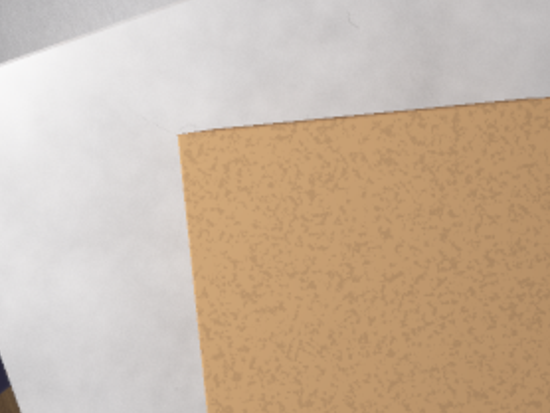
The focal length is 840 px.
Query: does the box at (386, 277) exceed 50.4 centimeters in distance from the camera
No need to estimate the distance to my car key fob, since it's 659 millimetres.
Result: No
